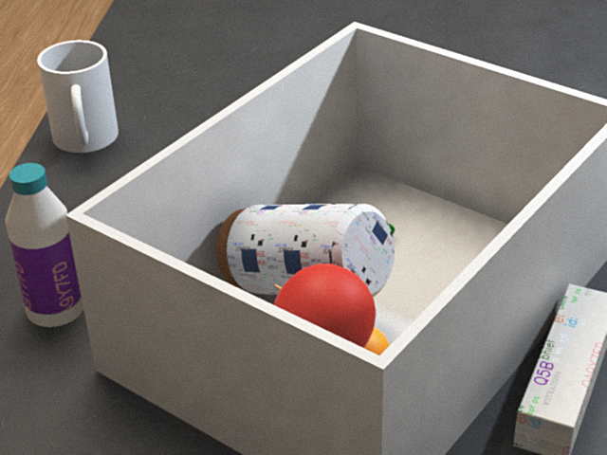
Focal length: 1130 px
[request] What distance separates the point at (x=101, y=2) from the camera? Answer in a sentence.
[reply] That's 339.3 cm.
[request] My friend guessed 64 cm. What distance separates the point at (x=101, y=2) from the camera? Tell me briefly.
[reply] 339.3 cm or so.
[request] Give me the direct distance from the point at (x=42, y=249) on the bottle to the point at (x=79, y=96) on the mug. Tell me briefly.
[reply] Somewhere around 27.2 cm.
